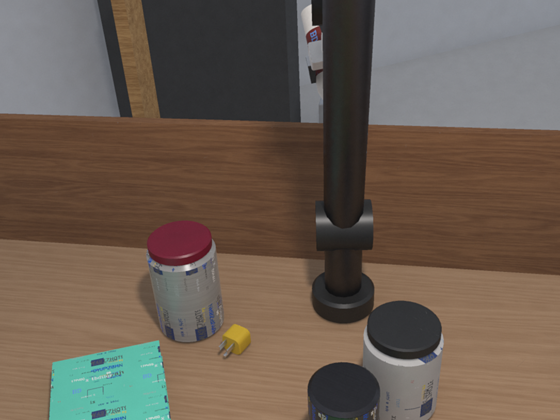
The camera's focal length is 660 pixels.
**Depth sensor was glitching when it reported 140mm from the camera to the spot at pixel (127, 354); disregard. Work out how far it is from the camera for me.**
834mm.

